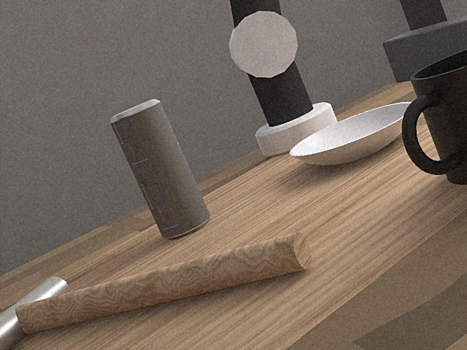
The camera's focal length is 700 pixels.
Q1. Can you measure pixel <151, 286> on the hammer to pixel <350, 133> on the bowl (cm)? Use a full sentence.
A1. Pixel <151, 286> on the hammer and pixel <350, 133> on the bowl are 35.2 centimetres apart.

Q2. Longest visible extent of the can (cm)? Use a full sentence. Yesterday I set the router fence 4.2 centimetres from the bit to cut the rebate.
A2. The span of the can along its longest direction is 13.4 centimetres.

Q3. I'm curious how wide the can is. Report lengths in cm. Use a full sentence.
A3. The physical width of the can comes out to 5.1 centimetres.

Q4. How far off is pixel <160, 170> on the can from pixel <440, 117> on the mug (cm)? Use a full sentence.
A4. A string stretched from pixel <440, 117> on the mug to pixel <160, 170> on the can would measure 28.4 centimetres.

